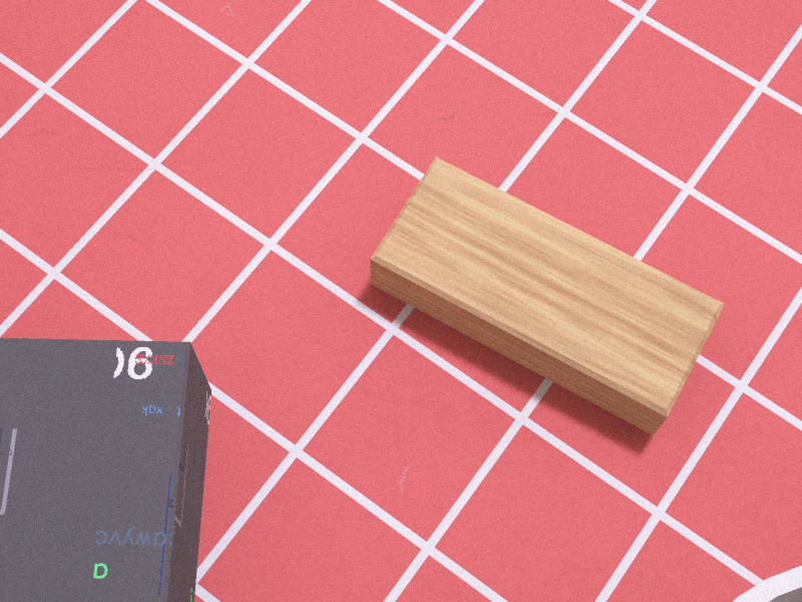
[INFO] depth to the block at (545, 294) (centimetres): 29.6
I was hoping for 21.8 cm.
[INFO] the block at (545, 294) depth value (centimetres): 29.6
